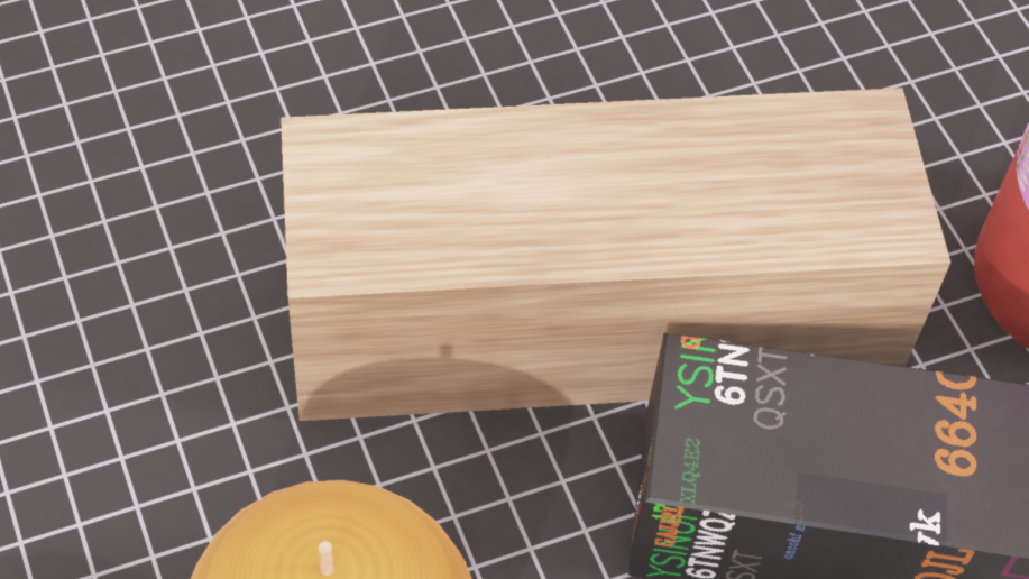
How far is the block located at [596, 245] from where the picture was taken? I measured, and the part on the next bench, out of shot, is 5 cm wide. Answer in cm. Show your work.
True size ≈ 7.3 cm
Endpoints: (610, 102), (625, 401)
Size in pixels = √((625 - 610)² + (401 - 102)²) = 299 px
Focal length ≈ 1850 px
Distance = focal length × true size / size in pixels = 1850 × 7.3 / 299 = 45.2 cm
